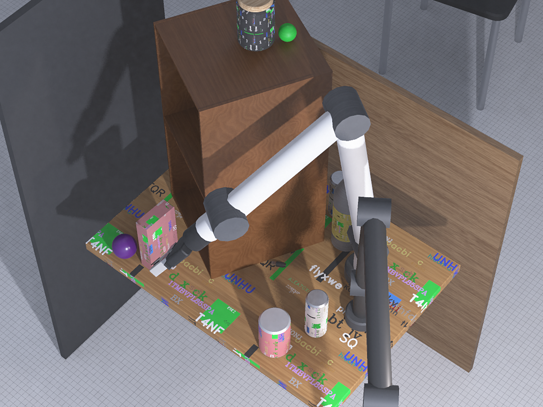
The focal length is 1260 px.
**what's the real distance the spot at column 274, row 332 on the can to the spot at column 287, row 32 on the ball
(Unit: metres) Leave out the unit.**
0.68

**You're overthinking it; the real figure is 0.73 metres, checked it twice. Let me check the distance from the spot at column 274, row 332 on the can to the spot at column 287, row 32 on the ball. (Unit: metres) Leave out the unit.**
0.73

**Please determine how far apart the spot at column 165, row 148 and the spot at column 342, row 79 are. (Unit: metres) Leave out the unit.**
0.69

